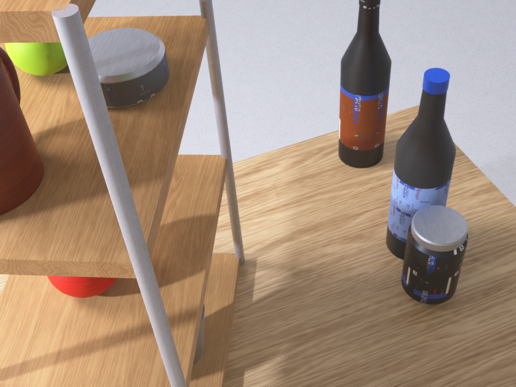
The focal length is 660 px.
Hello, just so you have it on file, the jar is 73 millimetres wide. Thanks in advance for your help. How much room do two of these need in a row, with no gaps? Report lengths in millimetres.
146 millimetres
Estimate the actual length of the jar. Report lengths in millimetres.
139 millimetres
